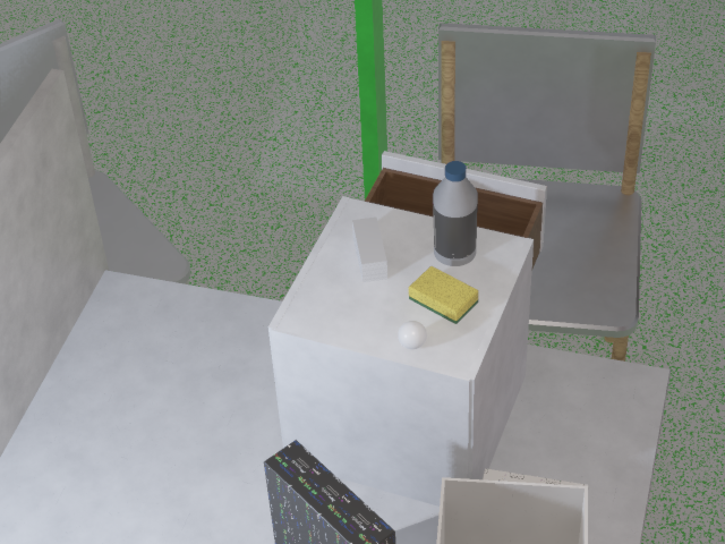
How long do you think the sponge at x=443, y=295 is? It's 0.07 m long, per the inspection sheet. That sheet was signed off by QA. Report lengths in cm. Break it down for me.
Physical span ~ 7.0 cm, as given
There's nothing to calculate: the length is 7.0 cm.
